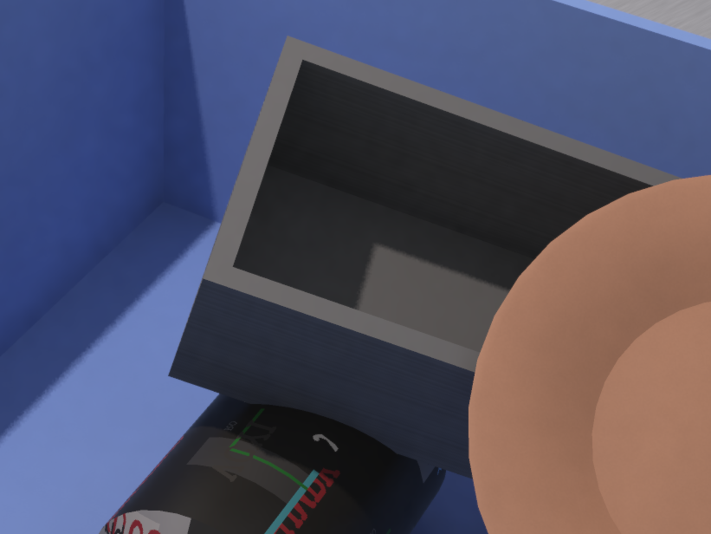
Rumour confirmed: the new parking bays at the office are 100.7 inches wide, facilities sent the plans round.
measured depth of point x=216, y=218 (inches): 33.2
